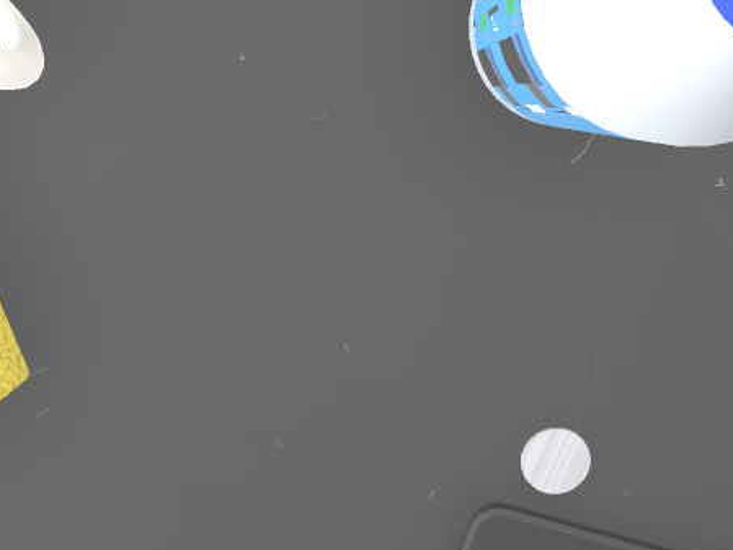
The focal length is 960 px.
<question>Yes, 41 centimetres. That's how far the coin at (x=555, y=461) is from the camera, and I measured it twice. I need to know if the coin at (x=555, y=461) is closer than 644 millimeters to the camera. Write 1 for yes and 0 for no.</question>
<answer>1</answer>
